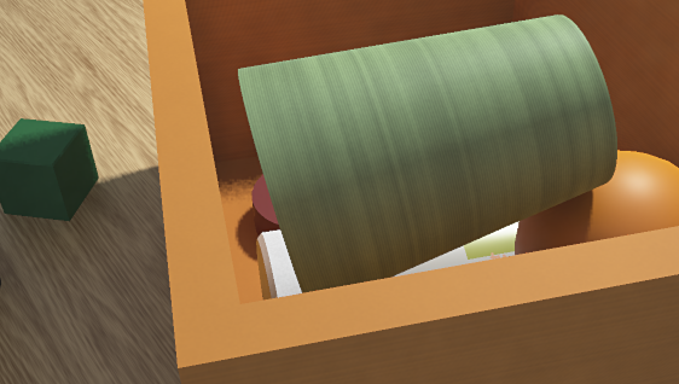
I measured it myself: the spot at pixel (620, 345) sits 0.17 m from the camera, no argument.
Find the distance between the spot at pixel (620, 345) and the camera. 0.17 m
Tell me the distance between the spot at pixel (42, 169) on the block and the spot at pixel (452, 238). 0.267 m
